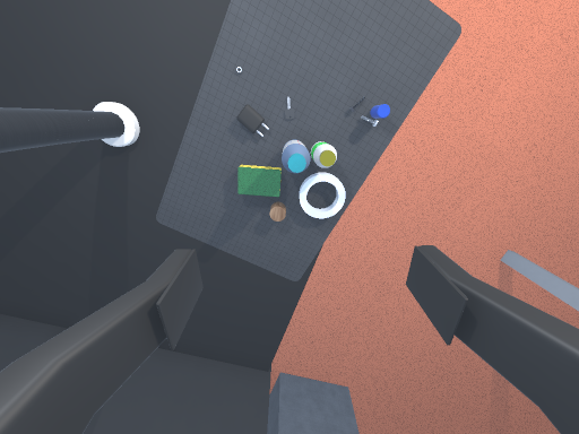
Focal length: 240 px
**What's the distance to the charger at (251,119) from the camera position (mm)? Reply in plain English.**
The camera sees the charger at (251,119) at a depth of 496 mm.

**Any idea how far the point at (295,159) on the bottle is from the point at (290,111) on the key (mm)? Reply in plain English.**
The 3D distance between the point at (295,159) on the bottle and the point at (290,111) on the key comes to 182 mm.

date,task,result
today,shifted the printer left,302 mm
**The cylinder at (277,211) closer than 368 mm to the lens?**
no

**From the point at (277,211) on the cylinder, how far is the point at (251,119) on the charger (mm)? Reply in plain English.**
In the real scene, the point at (277,211) on the cylinder and the point at (251,119) on the charger are separated by 210 mm, point to point.

